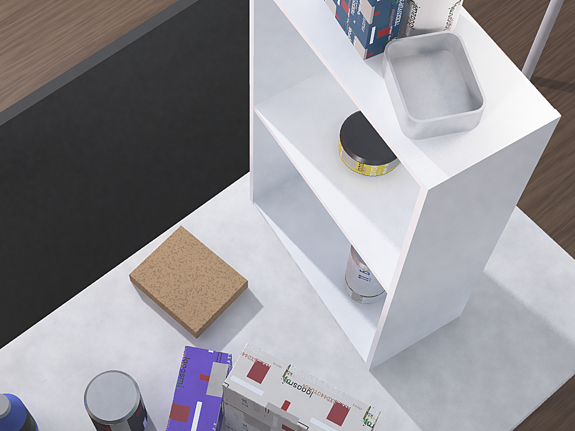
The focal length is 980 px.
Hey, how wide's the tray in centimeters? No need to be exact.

approximately 9 cm

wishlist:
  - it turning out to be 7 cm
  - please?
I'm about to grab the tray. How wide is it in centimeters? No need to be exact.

approximately 9 cm

